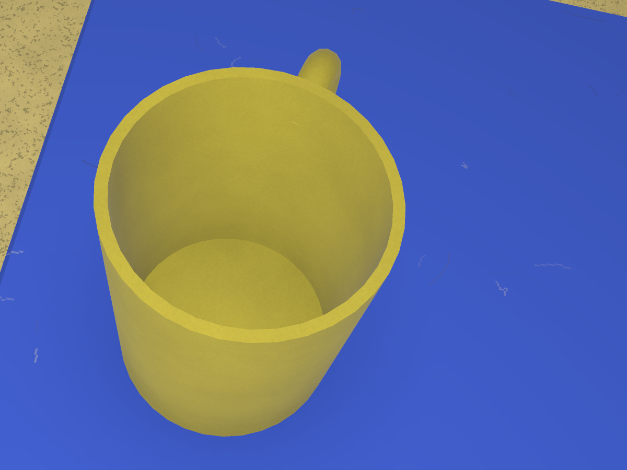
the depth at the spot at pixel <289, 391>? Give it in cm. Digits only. 21
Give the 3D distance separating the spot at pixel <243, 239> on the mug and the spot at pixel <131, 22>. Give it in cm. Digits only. 11
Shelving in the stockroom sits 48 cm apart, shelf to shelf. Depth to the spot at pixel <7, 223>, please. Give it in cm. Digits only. 109
